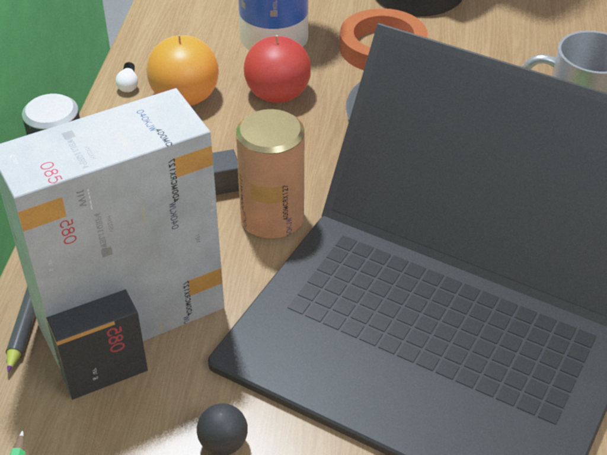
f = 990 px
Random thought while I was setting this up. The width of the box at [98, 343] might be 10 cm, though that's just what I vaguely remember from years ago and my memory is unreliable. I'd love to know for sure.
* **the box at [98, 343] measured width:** 7.3 cm
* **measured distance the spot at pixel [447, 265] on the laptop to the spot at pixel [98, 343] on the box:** 34.7 cm
